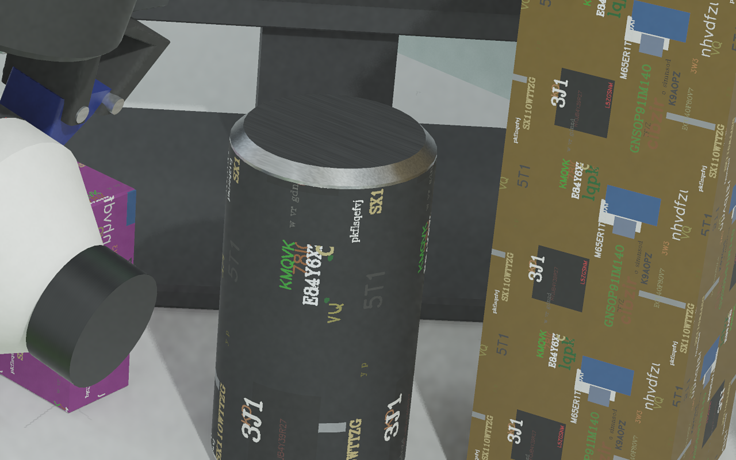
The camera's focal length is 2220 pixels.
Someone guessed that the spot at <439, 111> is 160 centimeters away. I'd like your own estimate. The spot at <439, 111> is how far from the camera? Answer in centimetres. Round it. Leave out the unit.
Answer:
103
